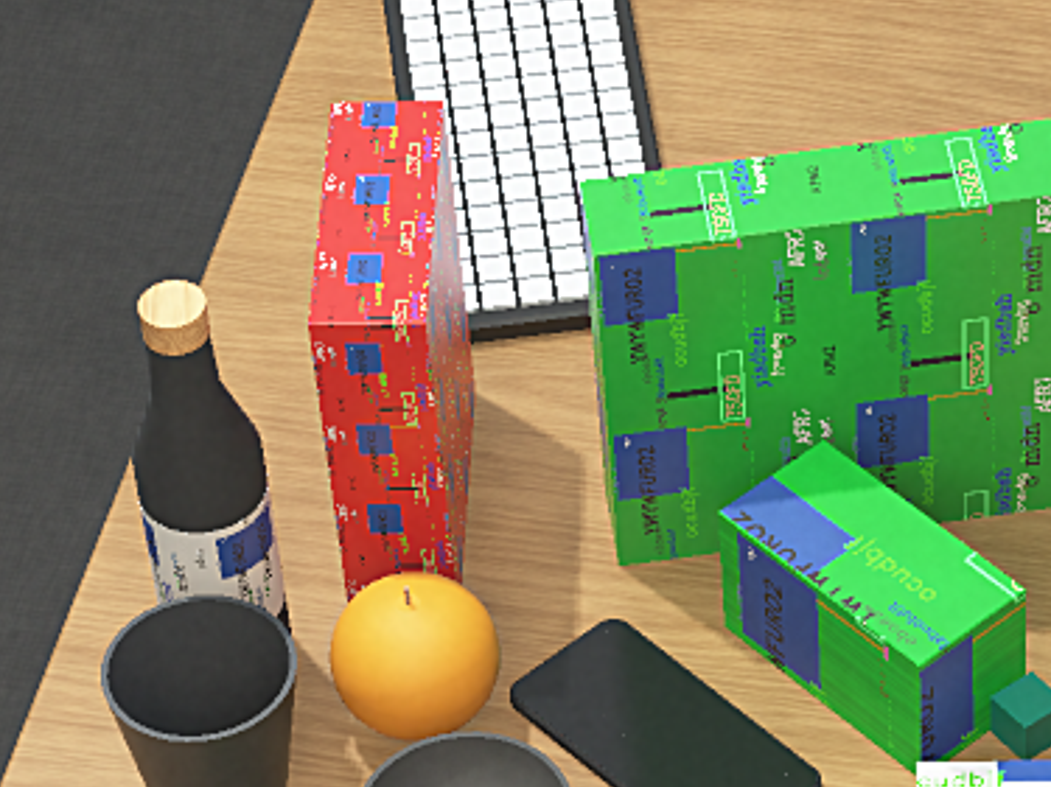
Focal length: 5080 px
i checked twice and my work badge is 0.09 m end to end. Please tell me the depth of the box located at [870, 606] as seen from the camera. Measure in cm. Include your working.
Real size ≈ 14.8 cm
Edges: (738, 502), (988, 696)
Size in pixels = √((988 - 738)² + (696 - 502)²) = 316 px
Depth = focal length × real size / size in pixels = 5080 × 14.8 / 316 = 237.9 cm
